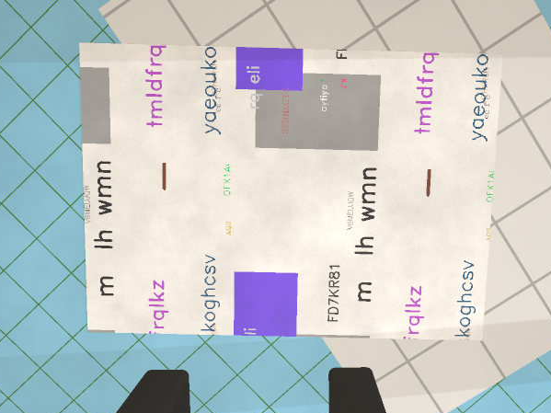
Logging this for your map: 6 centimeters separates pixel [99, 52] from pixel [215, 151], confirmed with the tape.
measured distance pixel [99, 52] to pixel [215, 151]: 6 centimeters.
